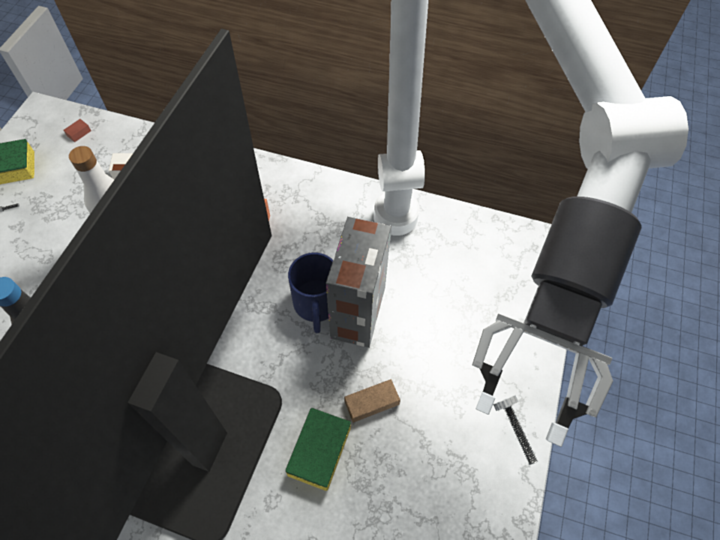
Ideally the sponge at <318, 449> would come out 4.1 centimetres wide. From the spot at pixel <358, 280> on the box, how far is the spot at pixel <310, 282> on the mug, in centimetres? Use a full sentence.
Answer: The distance from the spot at pixel <358, 280> on the box to the spot at pixel <310, 282> on the mug is 20.8 cm.
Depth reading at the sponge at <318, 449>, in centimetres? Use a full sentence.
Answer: Seen from the camera, the sponge at <318, 449> lies at a depth of 80.1 cm.
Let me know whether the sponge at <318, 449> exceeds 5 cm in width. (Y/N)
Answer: Y
